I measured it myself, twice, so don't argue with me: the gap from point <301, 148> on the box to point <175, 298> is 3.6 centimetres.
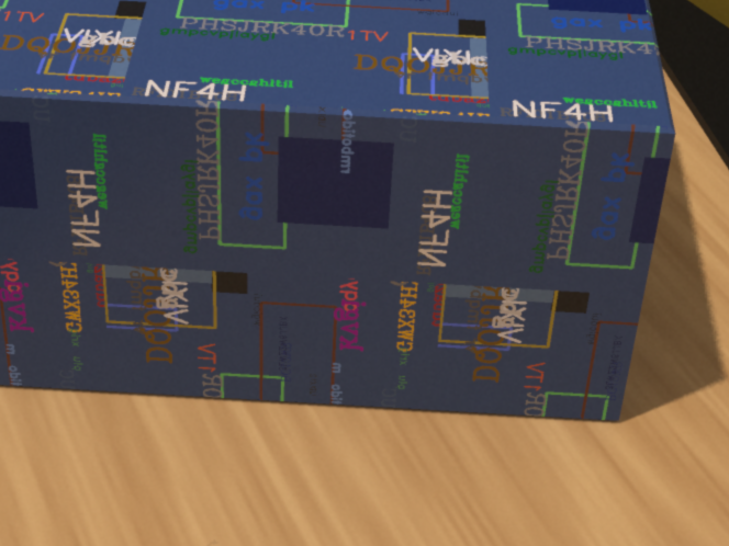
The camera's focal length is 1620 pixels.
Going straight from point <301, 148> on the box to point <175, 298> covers 3.6 centimetres.
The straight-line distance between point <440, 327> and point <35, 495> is 6.9 centimetres.
